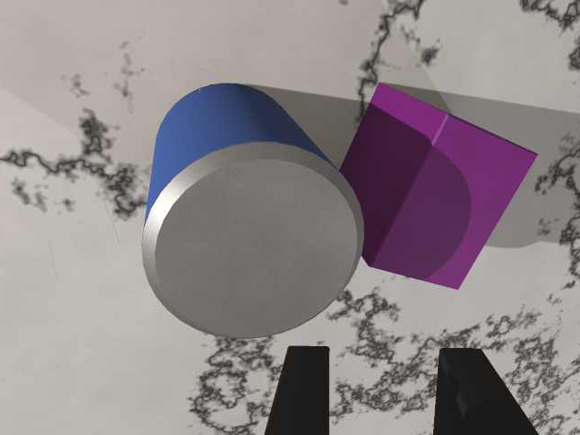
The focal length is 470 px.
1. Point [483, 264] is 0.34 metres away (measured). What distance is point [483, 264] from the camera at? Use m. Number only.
0.34
